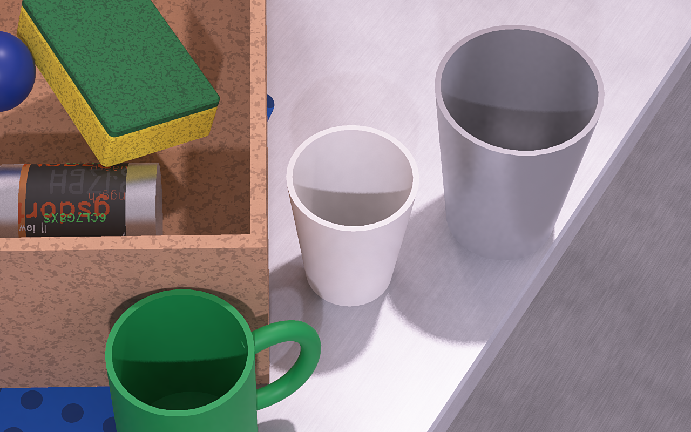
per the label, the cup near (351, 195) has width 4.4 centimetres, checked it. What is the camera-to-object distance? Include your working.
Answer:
Physical size: about 4.4 cm (as stated)
Edge pixels: (296, 226), (413, 202)
Size in the image = sqrt((413 - 296)^2 + (226 - 202)^2) = 119 px
Focal length: about 1840 px
Depth = focal length * physical size / size in the image = 1840 * 4.4 / 119 = 68.0 cm
